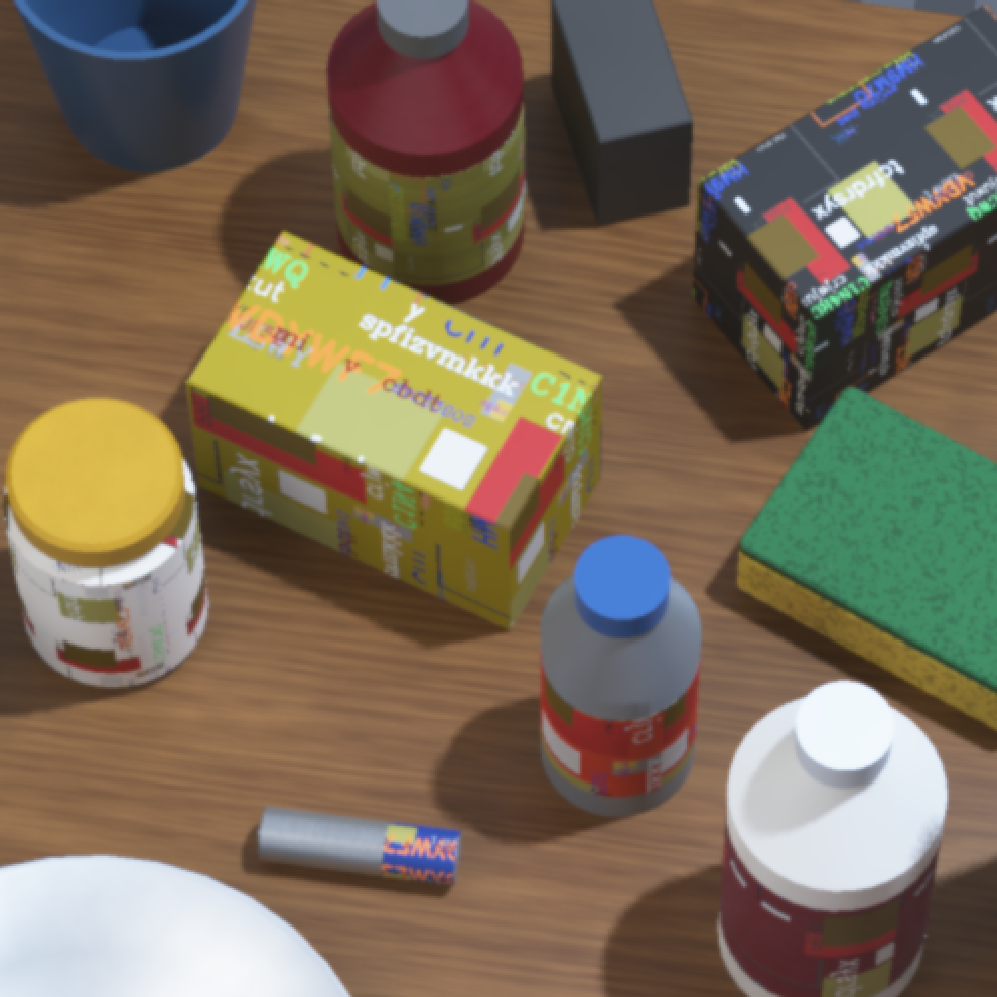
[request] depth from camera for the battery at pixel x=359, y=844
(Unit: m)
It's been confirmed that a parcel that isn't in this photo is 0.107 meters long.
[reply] It's roughly 1.69 m from the lens.
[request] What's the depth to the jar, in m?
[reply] About 1.64 m.
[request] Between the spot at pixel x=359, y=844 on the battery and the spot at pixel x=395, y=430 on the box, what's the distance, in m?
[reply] Approximately 0.14 m.
